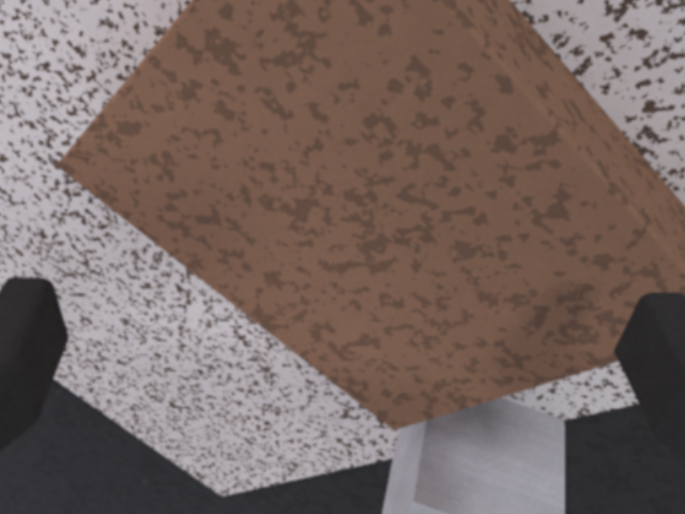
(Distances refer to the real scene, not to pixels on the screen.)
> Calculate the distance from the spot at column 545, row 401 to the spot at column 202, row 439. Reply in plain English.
162 millimetres
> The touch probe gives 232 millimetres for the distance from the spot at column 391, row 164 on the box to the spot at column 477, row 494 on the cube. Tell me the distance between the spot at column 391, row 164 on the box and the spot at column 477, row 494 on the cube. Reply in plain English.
232 millimetres, going by the figure you gave.
